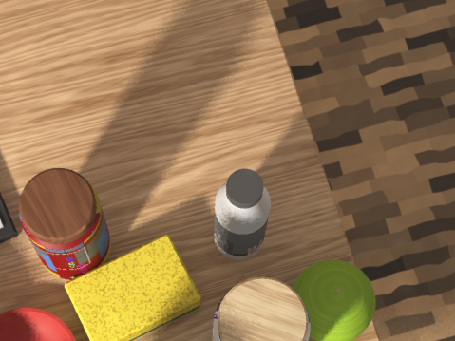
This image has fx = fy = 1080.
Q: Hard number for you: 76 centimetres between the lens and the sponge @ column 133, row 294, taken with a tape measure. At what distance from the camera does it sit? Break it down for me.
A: Depth = 76.0 cm (given)
No estimate is needed, so the answer is 76.0 cm.
